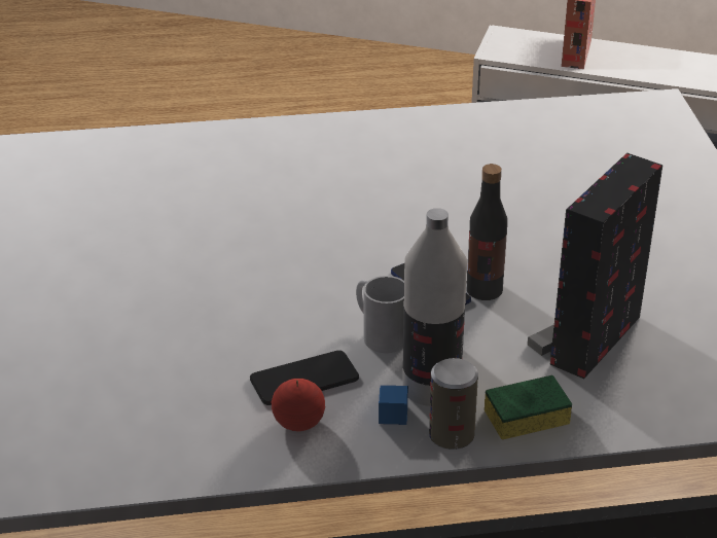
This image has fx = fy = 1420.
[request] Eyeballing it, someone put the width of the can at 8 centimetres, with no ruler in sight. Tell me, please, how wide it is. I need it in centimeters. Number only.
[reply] 6
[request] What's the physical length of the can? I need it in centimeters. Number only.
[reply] 13
